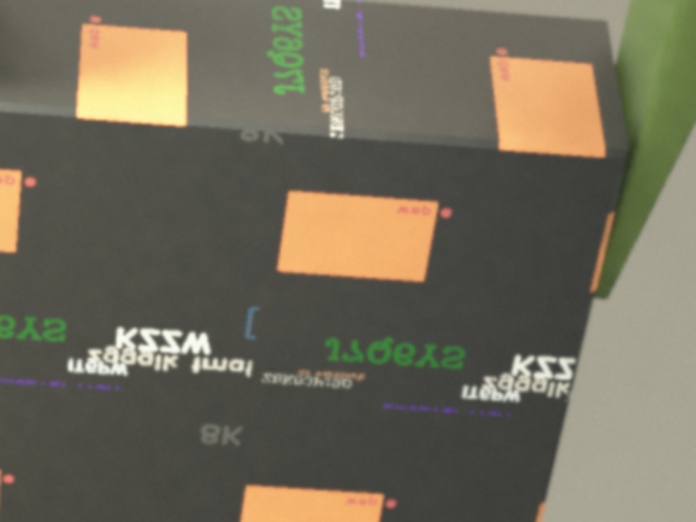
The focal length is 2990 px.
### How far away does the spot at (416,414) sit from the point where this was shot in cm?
39.2 centimetres

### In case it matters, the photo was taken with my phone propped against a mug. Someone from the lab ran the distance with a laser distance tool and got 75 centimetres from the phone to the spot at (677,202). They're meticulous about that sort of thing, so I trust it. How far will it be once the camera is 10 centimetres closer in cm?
65 centimetres

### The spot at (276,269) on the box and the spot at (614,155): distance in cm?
4.6 centimetres

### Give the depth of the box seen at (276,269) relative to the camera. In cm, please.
38.3 centimetres

